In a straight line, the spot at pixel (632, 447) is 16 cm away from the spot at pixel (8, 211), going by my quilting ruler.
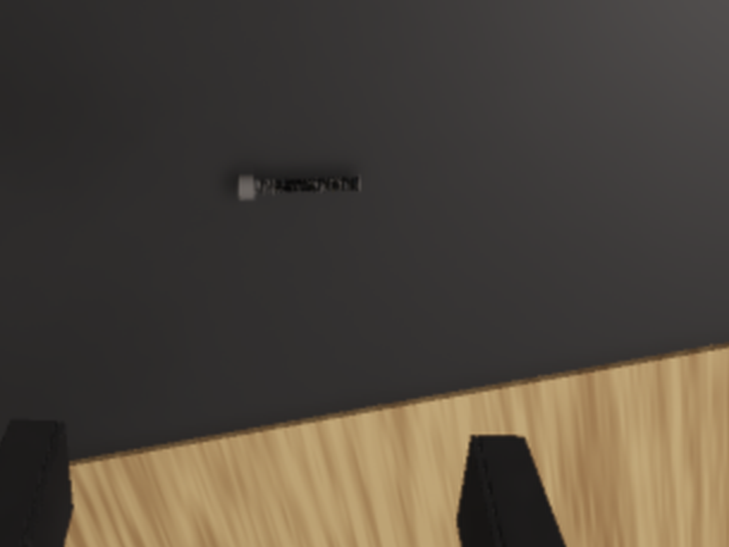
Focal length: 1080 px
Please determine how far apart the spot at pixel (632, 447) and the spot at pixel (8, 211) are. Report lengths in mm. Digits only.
160

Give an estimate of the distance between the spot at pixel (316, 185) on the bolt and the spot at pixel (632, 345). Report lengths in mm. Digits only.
86

